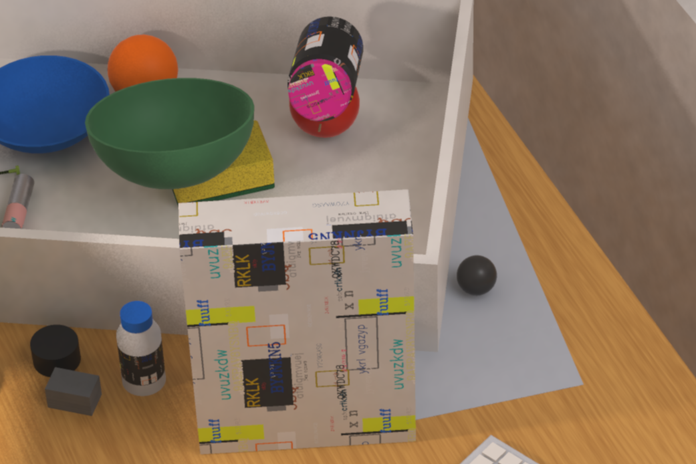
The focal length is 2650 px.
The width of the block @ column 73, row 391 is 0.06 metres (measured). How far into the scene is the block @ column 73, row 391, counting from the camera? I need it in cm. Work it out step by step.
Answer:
Real span ≈ 6.0 cm (given)
Edge pixels: (46, 386), (100, 396)
Span in pixels = √((100 - 46)² + (396 - 386)²) = 55 px
Depth = focal length · real span / span in pixels = 2650 · 6.0 / 55 = 289.1 cm
